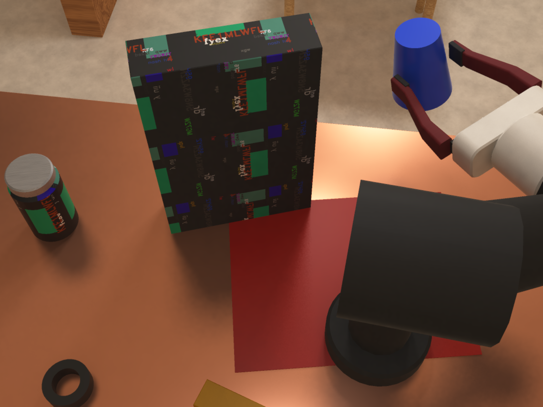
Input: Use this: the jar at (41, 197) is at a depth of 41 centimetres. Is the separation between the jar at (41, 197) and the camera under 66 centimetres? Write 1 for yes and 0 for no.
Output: 1
